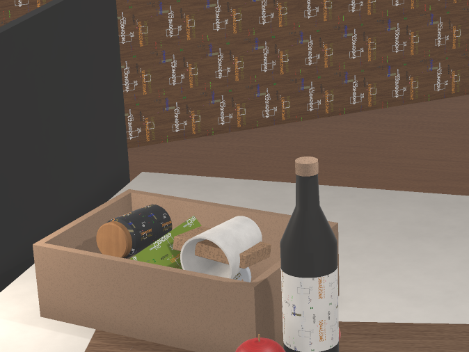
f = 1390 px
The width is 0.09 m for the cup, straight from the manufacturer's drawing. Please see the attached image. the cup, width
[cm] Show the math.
True size = 9.0 cm (your figure)
No estimate is needed, so the answer is 9.0 cm.
